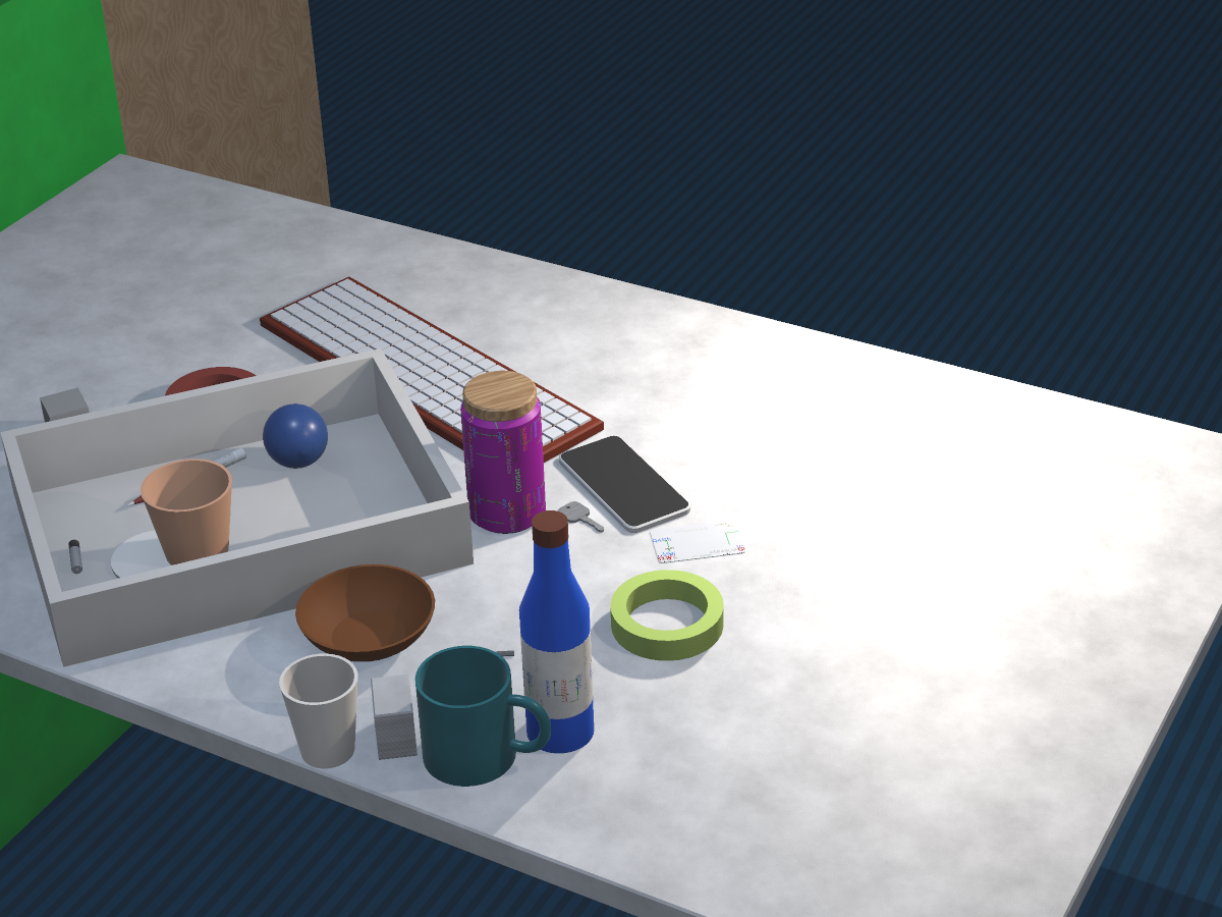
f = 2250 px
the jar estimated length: 16 cm.
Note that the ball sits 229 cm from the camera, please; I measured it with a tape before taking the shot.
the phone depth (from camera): 229 cm.
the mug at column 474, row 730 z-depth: 190 cm.
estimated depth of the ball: 229 cm.
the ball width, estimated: 7 cm.
